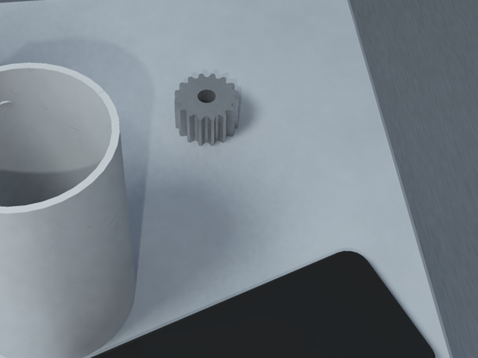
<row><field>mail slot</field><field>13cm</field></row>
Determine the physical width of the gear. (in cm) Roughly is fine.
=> 3
